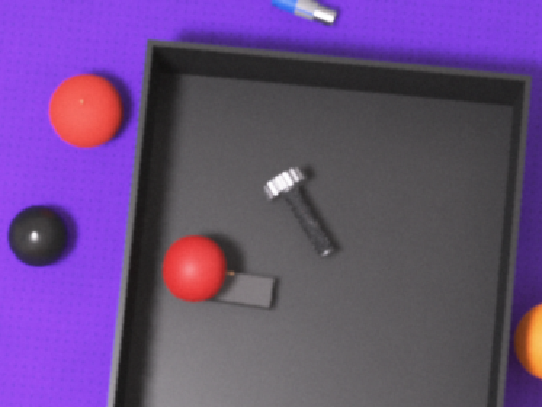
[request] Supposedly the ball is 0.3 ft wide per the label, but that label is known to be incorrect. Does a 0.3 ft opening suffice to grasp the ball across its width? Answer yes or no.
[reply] yes
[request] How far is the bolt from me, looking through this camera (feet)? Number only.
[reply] 7.3
